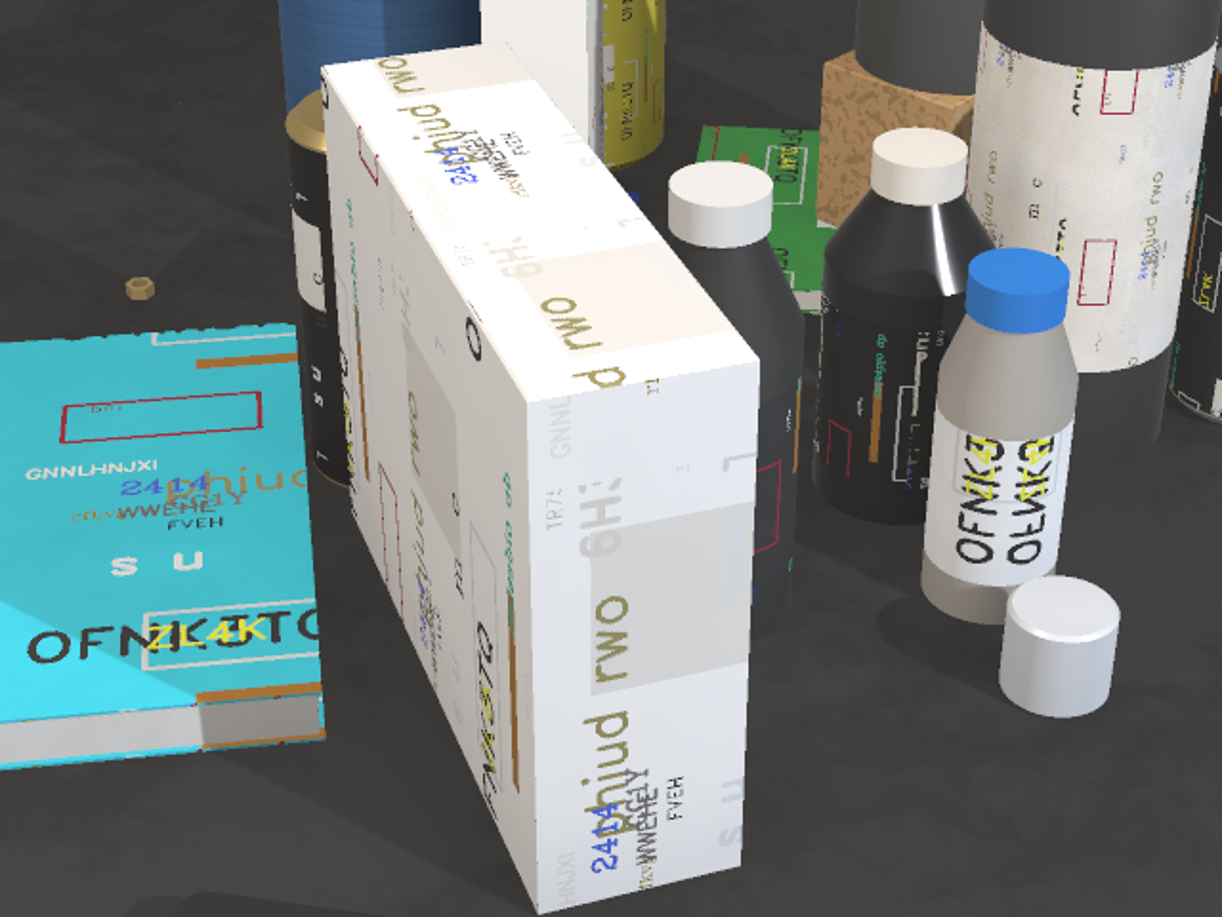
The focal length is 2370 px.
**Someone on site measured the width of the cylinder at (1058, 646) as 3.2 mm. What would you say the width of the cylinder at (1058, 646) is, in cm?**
Roughly 3.2 cm. The 3.2 mm figure must have the wrong number or unit.

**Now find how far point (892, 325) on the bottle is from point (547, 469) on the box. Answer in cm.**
22.5 cm

